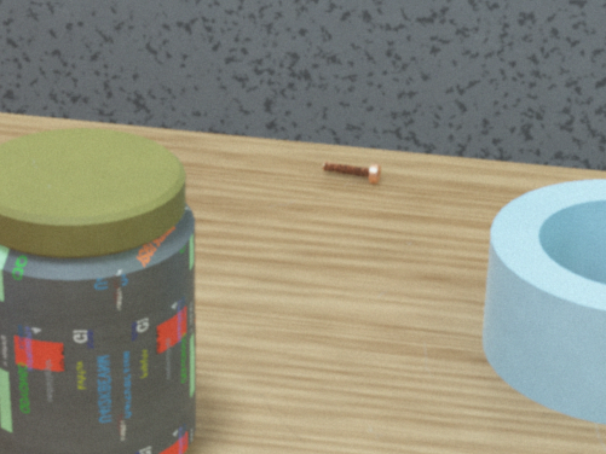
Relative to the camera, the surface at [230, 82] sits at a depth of 48.3 in.
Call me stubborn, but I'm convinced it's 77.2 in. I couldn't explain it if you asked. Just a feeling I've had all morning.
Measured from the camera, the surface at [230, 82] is 48.3 in away.
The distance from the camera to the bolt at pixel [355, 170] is 32.4 in.
